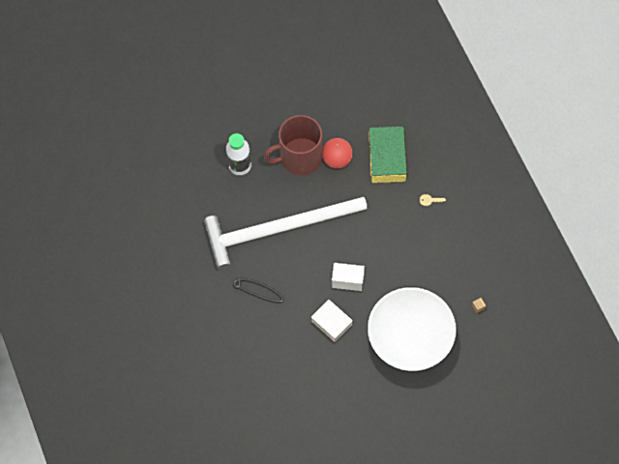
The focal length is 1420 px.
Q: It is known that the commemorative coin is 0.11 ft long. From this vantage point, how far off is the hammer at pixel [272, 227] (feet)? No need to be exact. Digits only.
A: 10
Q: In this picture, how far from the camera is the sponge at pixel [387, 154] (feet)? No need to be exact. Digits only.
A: 10
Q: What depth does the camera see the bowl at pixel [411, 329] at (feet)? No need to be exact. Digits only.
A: 9
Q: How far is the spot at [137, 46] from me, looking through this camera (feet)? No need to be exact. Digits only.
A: 10
